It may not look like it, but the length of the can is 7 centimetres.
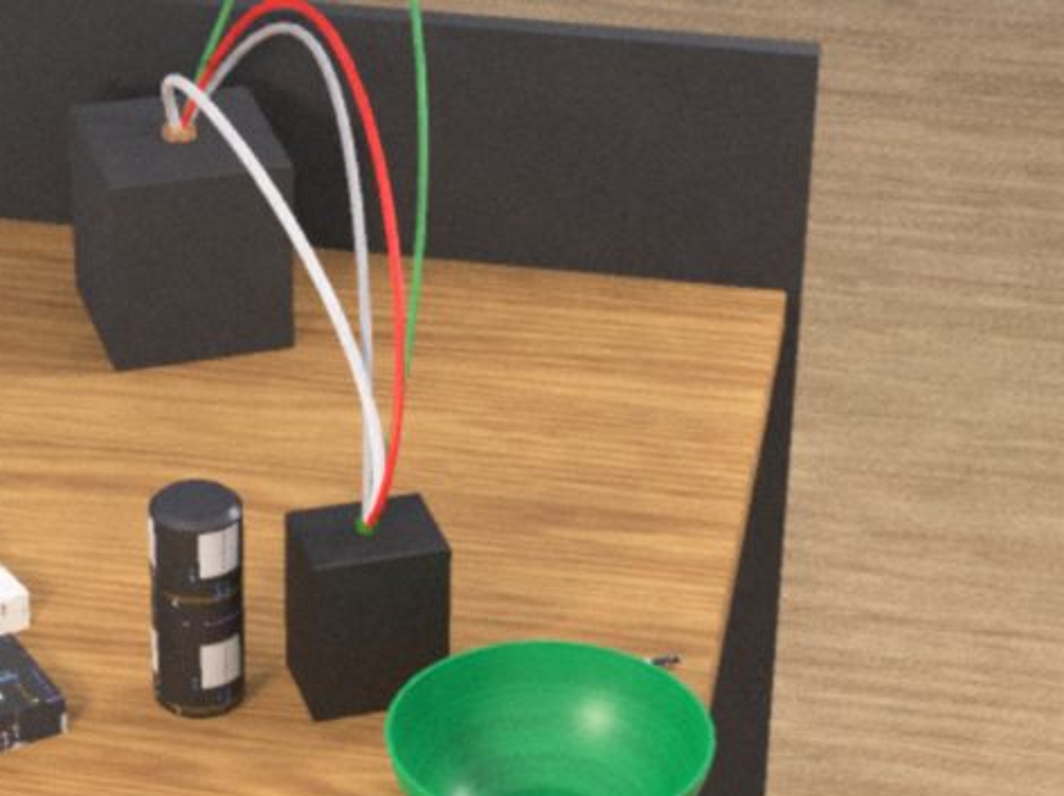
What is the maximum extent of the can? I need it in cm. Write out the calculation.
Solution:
Real size: about 7.0 cm (given)
No estimate is needed, so the answer is 7.0 cm.
